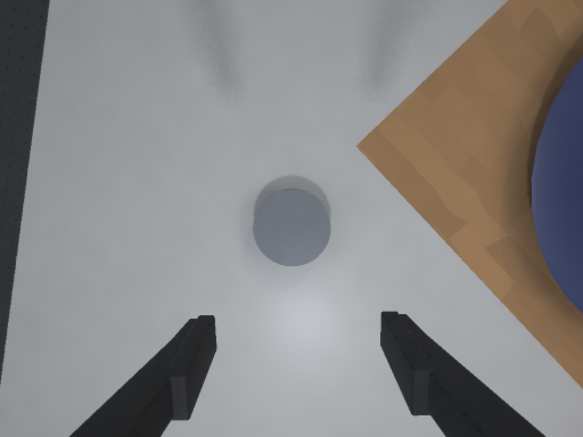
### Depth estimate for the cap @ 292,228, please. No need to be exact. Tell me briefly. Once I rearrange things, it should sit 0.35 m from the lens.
That's 0.27 m.

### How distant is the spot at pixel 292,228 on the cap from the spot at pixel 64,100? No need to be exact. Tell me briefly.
Just about 0.2 m.

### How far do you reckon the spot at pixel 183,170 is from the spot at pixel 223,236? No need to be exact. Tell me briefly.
Roughly 0.06 m.

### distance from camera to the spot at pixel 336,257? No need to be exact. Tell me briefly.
The depth is 0.29 m.

